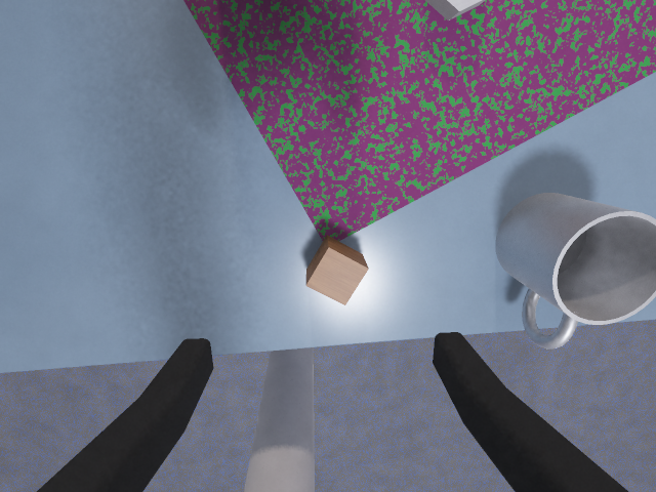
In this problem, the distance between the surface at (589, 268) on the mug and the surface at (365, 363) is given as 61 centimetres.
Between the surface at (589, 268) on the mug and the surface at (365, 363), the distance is 61 centimetres.
